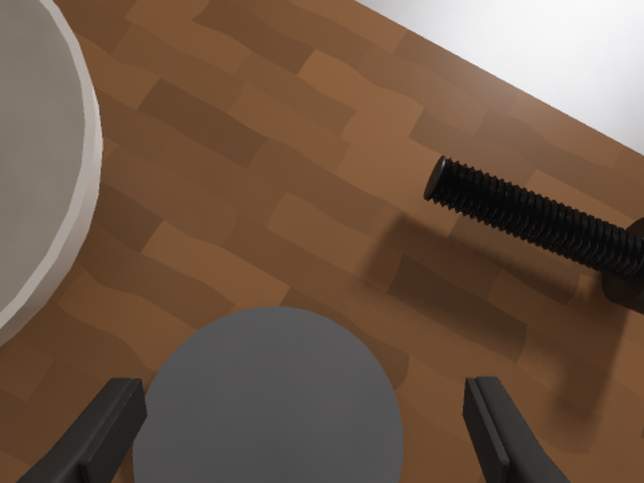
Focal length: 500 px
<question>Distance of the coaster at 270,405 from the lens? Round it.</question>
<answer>7 inches.</answer>
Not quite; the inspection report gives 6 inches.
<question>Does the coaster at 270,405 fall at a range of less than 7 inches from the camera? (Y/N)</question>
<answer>Y.</answer>
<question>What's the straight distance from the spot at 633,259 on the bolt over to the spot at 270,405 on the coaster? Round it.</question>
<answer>5 inches.</answer>
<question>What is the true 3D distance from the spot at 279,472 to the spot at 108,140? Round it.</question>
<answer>5 inches.</answer>
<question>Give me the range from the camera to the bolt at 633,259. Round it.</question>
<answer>6 inches.</answer>
